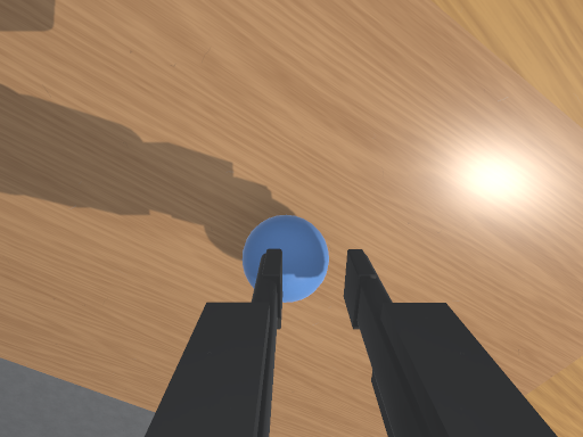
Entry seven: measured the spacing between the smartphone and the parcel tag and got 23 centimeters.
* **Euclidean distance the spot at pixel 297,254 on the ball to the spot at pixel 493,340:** 19 centimeters
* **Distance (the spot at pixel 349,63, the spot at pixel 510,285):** 19 centimeters
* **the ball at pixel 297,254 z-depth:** 13 centimeters
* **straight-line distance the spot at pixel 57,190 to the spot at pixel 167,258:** 8 centimeters
